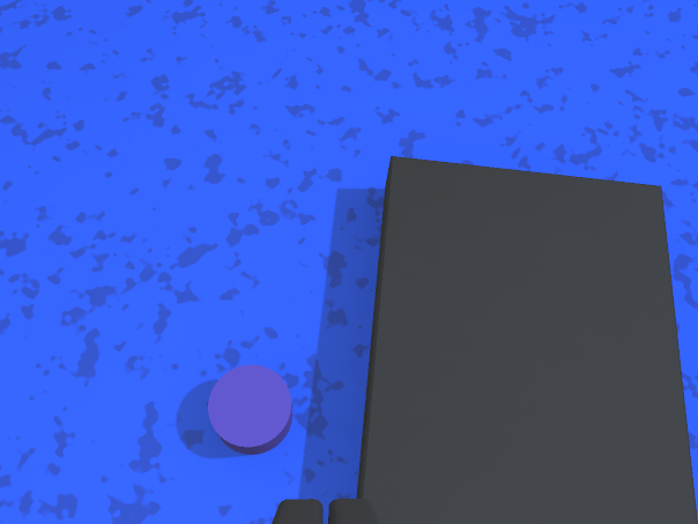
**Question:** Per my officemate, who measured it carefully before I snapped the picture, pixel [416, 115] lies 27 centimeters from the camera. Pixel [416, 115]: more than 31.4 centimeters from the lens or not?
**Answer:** No

